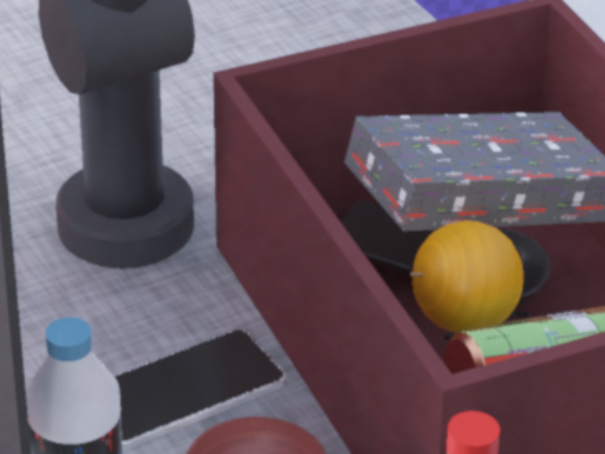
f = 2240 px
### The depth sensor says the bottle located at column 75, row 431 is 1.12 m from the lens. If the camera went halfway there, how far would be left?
0.56 m

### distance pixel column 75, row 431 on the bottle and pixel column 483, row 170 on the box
0.27 m

